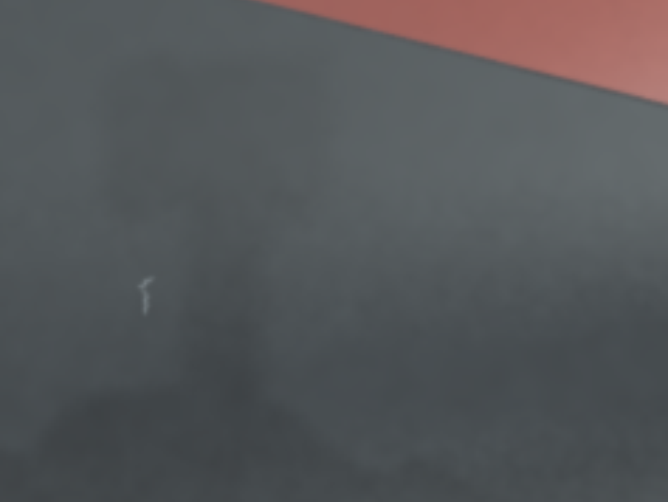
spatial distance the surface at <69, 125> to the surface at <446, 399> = 0.11 m
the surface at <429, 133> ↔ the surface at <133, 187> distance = 0.07 m
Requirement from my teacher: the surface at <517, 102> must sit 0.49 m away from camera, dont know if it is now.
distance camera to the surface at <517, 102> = 0.26 m
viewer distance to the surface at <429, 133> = 0.26 m
